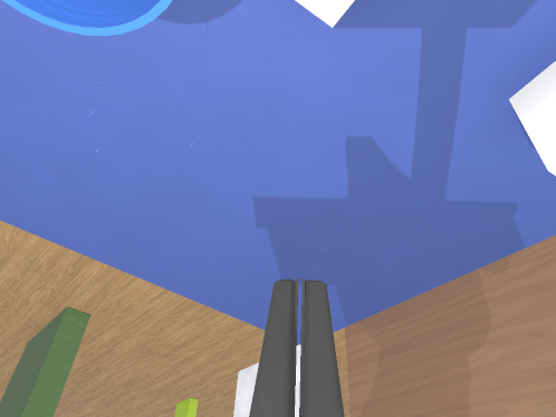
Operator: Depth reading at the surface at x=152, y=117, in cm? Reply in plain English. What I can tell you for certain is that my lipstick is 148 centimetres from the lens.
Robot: The surface at x=152, y=117 sits about 31.1 cm away.
